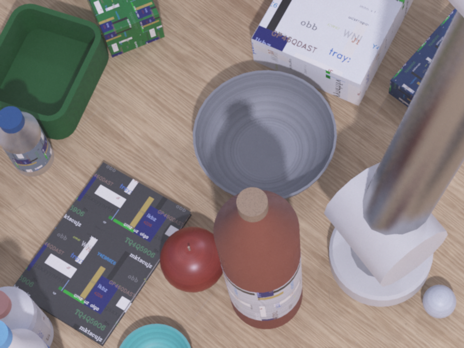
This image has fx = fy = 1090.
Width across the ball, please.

0.039 m.

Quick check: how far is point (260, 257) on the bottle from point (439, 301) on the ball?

0.29 m.

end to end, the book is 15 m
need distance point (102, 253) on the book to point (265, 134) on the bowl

0.256 m.

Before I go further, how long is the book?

I think there's been a mix-up: it looks like 0.195 m, not 15 m.

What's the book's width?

0.135 m.

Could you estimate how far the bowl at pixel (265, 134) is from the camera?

1.4 m.

